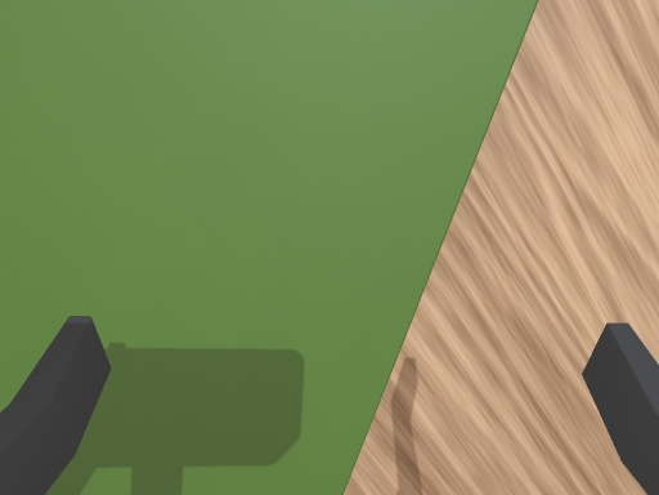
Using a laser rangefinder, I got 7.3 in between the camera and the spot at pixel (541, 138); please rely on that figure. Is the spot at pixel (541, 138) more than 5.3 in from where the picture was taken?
Yep
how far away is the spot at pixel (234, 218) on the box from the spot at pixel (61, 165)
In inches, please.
About 1.9 in
